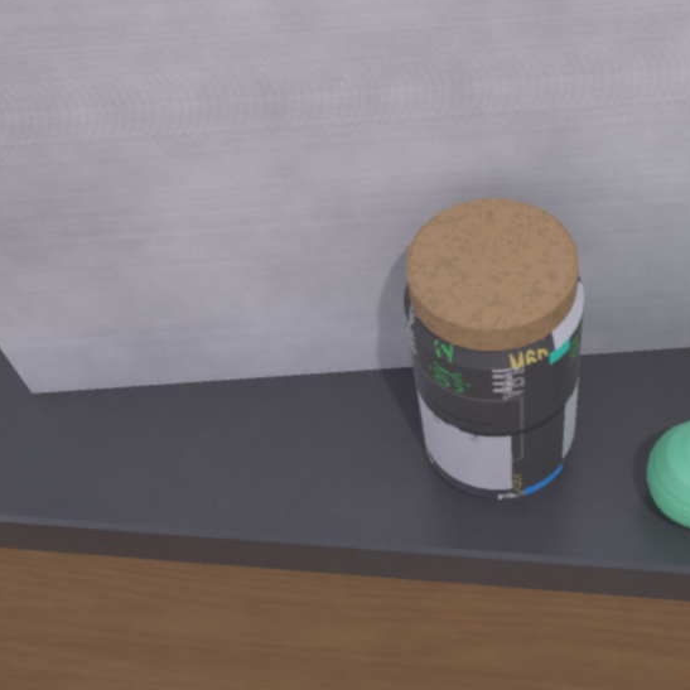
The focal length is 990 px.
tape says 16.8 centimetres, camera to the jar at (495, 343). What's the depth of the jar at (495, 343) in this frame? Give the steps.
Distance from the camera ~ 16.8 cm (from the question)
Answer: 16.8 cm
